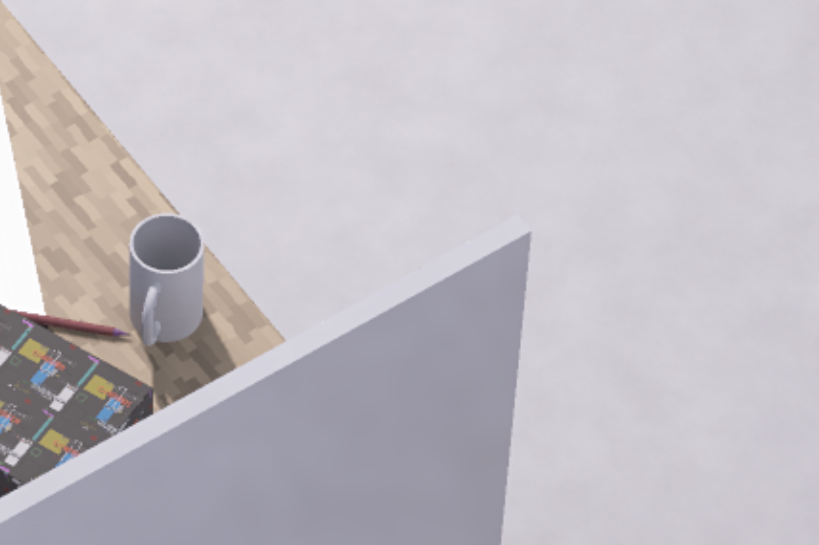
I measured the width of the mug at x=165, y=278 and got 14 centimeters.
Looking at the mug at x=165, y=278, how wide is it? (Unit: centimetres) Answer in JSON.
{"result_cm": 14}

